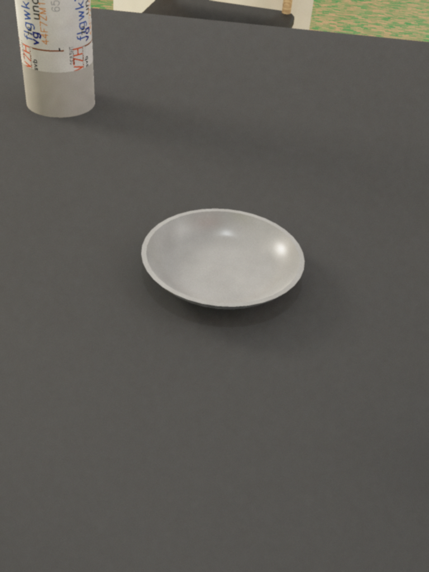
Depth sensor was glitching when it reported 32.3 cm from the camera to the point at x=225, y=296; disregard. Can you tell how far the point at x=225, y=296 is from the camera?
41.6 cm
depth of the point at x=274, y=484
31.9 cm
